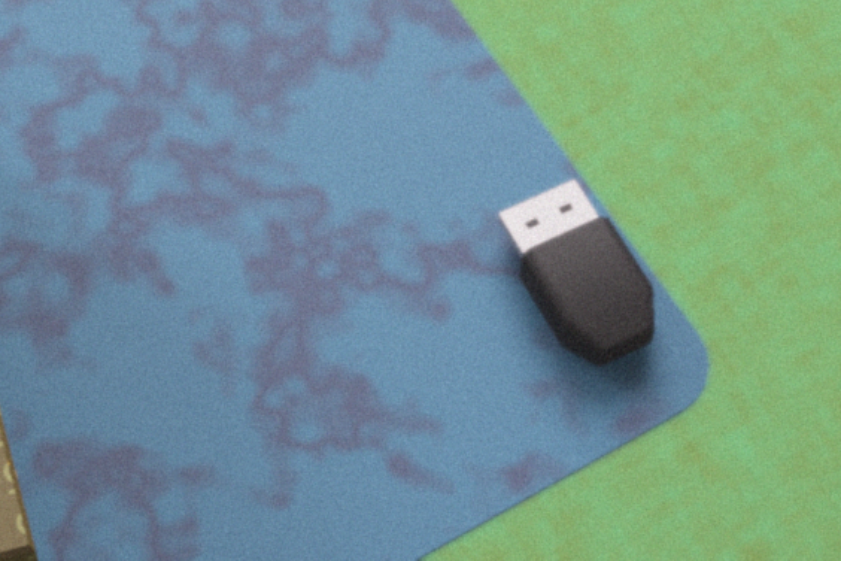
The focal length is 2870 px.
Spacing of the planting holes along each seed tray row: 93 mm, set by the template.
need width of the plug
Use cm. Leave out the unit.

1.7

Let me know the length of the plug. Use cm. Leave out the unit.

3

